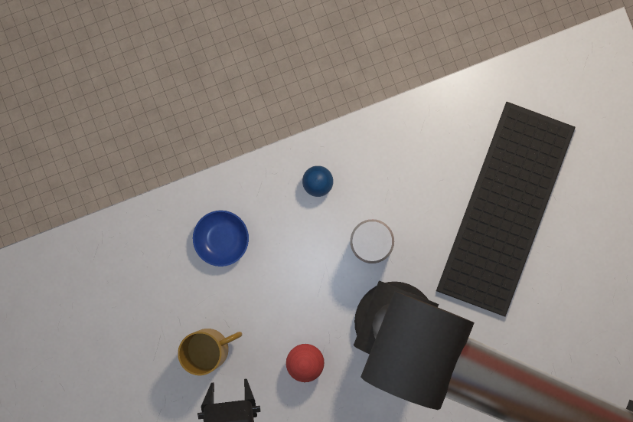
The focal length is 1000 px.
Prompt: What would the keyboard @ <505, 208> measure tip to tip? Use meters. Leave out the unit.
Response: 0.36

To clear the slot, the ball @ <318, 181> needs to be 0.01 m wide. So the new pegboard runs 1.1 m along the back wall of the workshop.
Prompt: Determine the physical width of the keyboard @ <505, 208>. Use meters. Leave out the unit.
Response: 0.13

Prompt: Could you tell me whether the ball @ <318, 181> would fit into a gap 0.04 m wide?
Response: no

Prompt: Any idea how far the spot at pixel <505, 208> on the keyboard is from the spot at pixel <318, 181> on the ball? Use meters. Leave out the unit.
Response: 0.33

